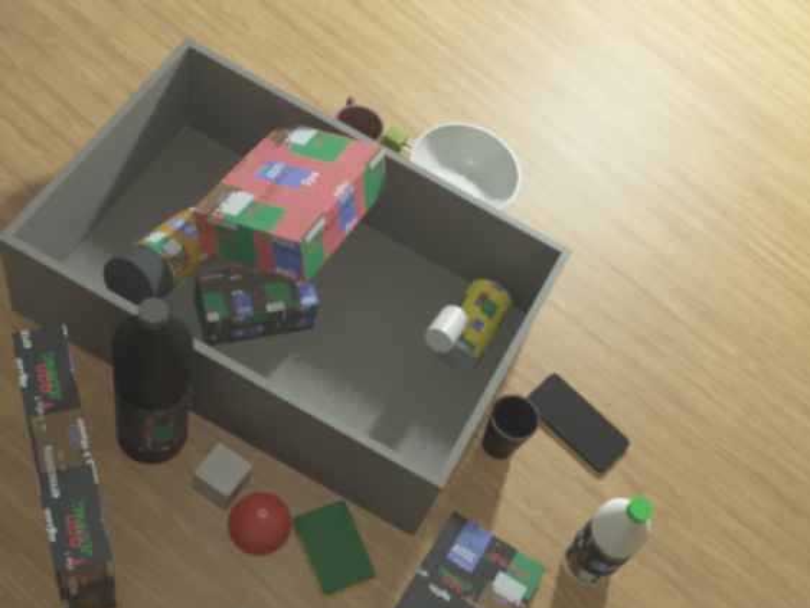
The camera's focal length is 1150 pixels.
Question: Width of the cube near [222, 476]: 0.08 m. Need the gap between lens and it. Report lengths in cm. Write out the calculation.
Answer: Real span = 8.0 cm (from the question)
Edges: (202, 463), (241, 490)
Span in pixels = sqrt((241 - 202)**2 + (490 - 463)**2) = 47 px
Distance = focal length * real span / span in pixels = 1150 * 8.0 / 47 = 195.7 cm
